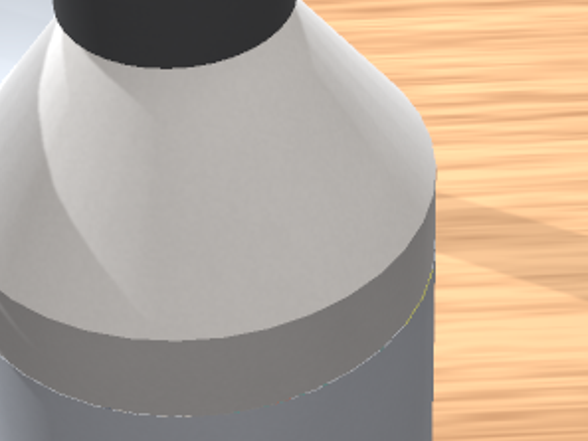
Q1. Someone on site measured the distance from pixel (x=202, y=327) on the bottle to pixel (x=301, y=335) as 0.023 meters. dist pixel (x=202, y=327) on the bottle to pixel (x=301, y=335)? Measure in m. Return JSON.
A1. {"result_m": 0.023}

